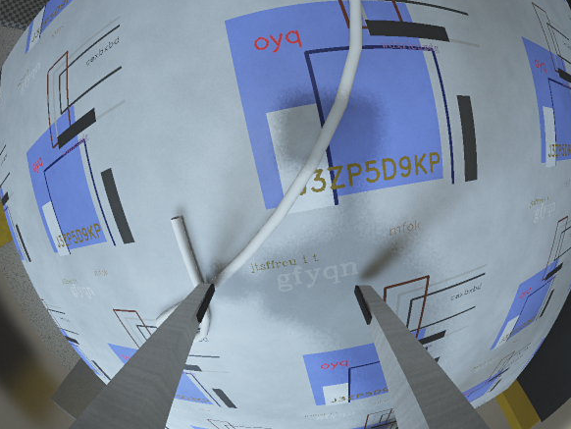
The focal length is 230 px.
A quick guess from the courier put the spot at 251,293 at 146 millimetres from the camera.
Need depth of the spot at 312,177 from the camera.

The depth of the spot at 312,177 is 104 millimetres.

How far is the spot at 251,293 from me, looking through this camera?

The depth of the spot at 251,293 is 126 millimetres.

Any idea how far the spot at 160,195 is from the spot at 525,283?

Between the spot at 160,195 and the spot at 525,283, the distance is 314 millimetres.

